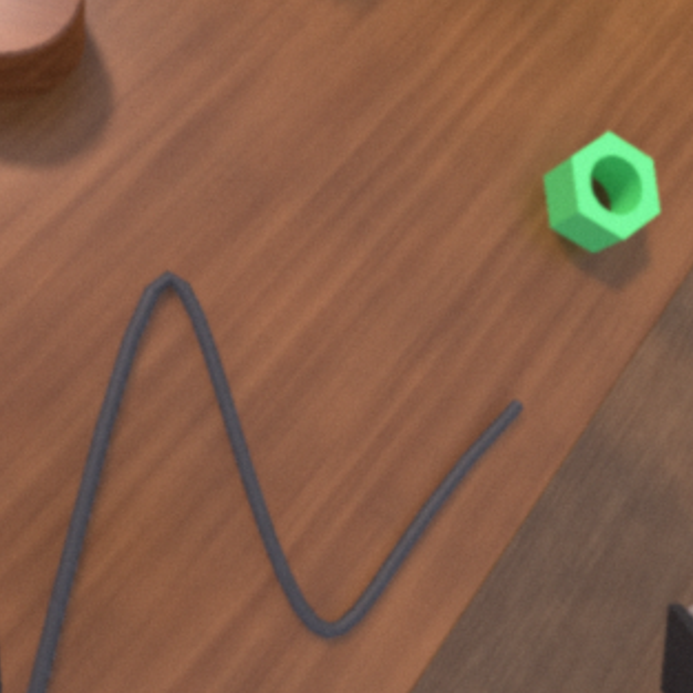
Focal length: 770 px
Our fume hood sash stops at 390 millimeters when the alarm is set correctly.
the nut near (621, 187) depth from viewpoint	323 millimeters
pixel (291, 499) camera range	268 millimeters
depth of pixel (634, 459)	1070 millimeters
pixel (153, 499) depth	254 millimeters
